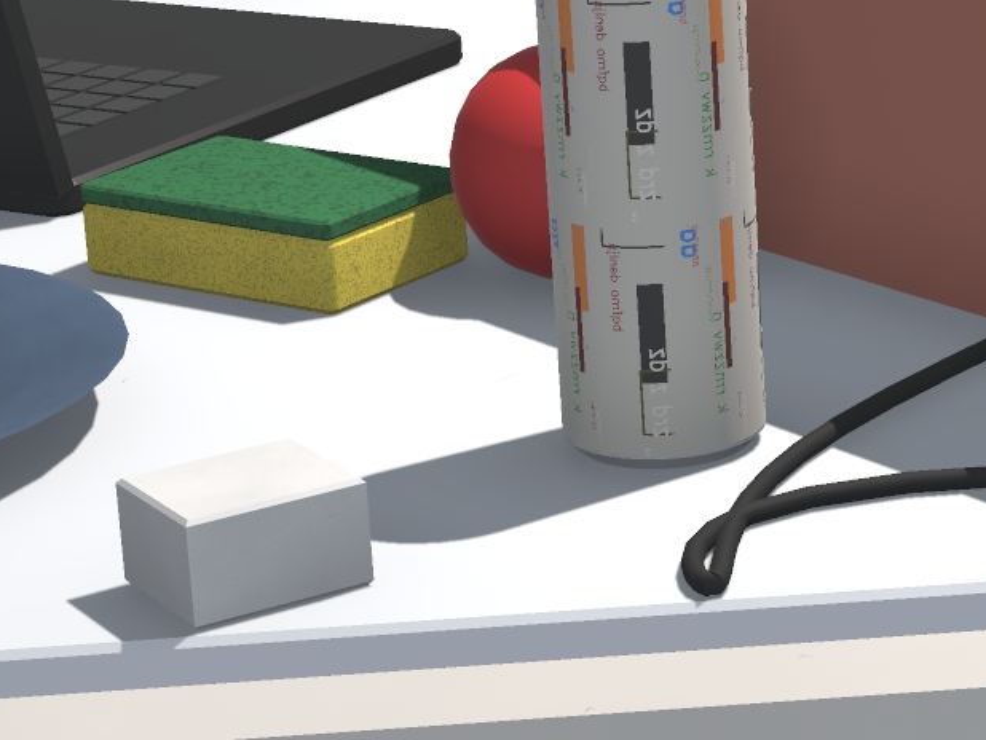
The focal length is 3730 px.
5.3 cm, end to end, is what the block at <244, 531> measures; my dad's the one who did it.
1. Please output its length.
5.3 cm
